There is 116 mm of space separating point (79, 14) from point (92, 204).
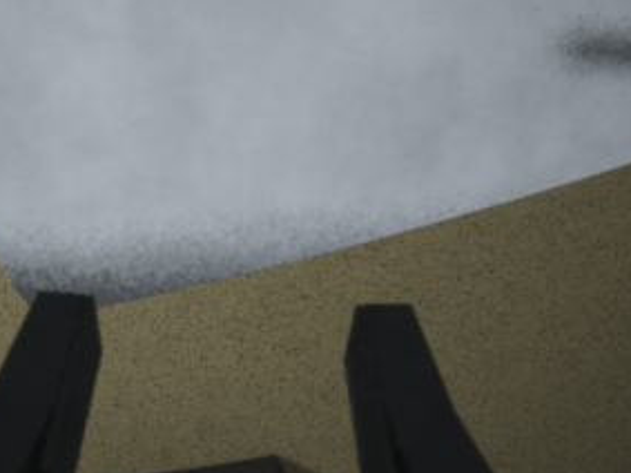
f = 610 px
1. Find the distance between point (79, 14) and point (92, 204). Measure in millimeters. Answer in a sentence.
You said it's 116 mm.
